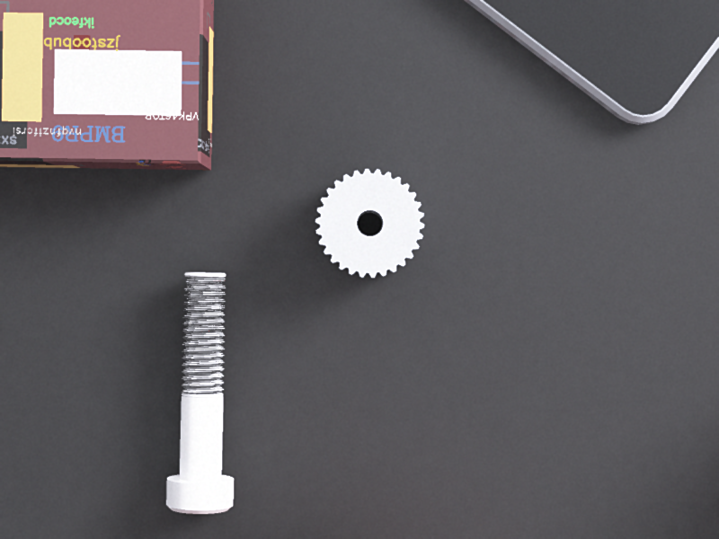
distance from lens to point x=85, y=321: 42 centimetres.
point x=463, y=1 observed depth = 42 centimetres
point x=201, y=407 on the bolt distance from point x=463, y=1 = 14 centimetres
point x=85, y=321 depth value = 42 centimetres
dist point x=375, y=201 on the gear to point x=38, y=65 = 10 centimetres
